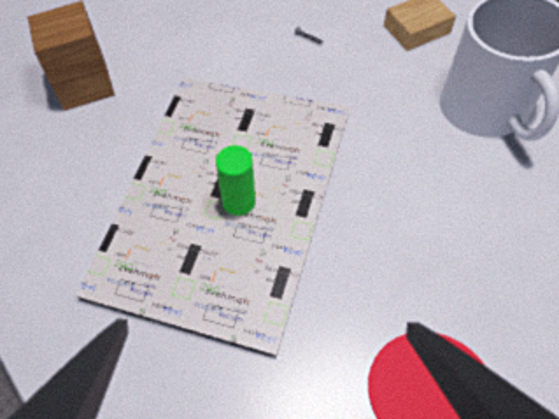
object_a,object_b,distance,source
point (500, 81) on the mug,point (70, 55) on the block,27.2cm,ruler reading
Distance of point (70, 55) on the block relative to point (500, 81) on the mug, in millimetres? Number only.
272
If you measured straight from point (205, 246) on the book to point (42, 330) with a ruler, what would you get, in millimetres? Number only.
110
